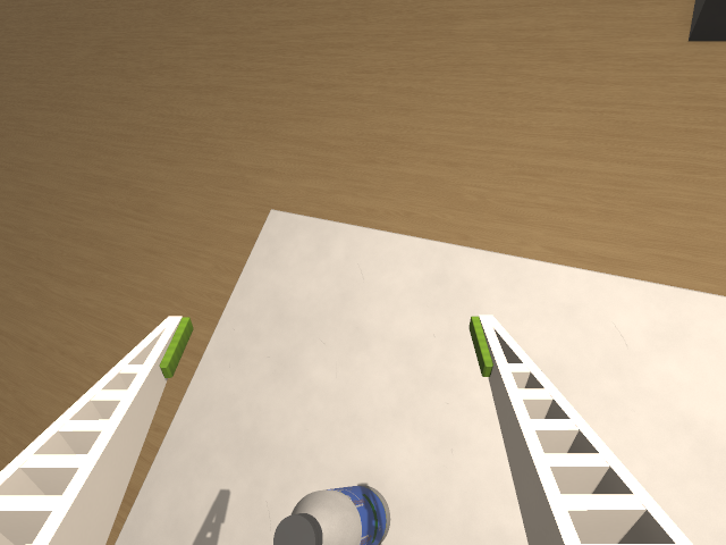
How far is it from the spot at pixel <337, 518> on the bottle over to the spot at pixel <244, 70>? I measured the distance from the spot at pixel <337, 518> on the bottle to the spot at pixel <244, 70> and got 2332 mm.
2332 mm.
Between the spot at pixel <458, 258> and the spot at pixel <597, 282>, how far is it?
Around 139 mm.
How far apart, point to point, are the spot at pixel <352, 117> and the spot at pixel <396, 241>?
Around 1490 mm.
